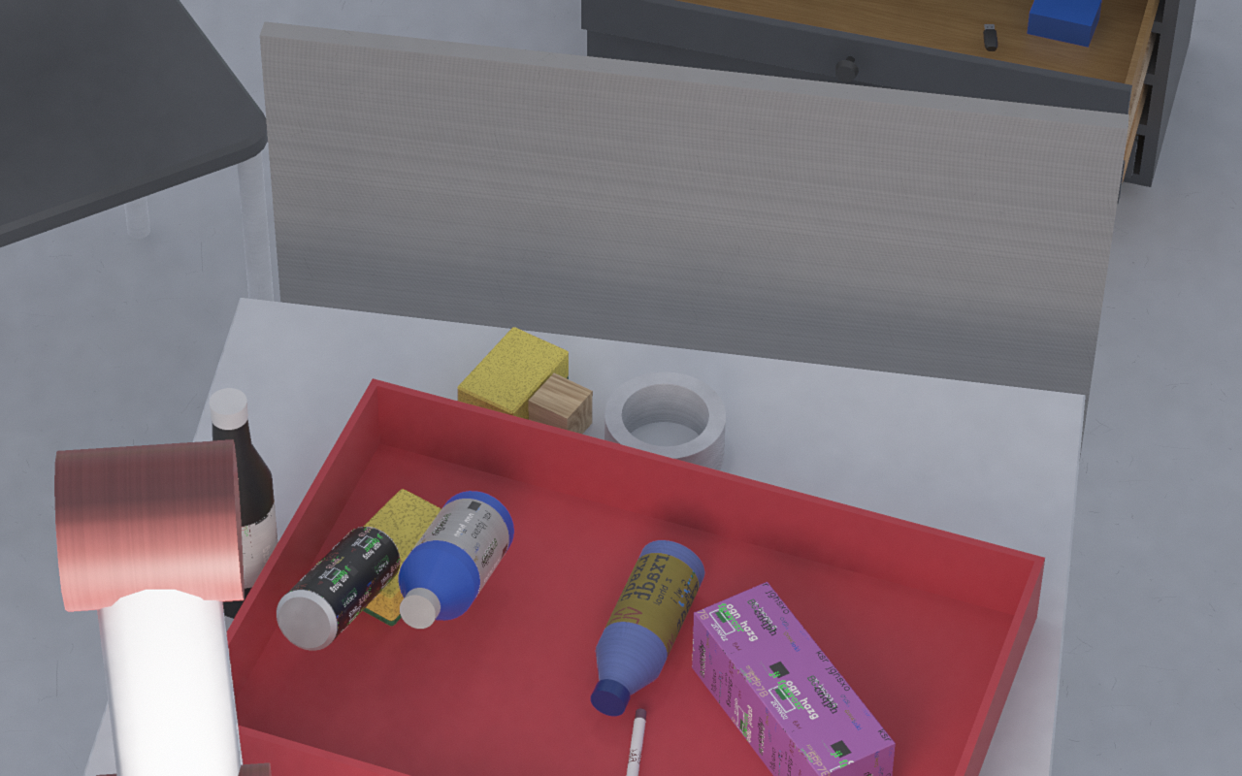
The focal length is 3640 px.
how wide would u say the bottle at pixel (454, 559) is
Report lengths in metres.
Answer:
0.06 meters.
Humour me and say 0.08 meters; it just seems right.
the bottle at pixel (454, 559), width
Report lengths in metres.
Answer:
0.06 meters.
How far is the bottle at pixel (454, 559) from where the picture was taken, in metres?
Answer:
2.93 meters.
